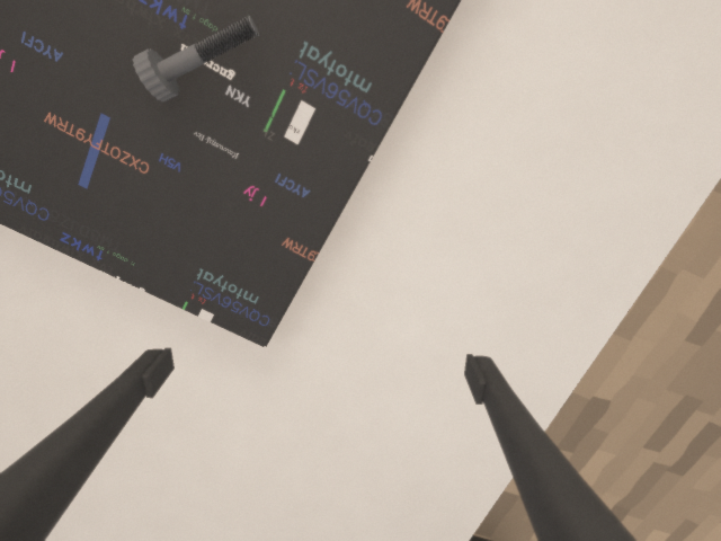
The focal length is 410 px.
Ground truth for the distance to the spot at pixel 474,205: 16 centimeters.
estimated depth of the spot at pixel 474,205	16 centimeters
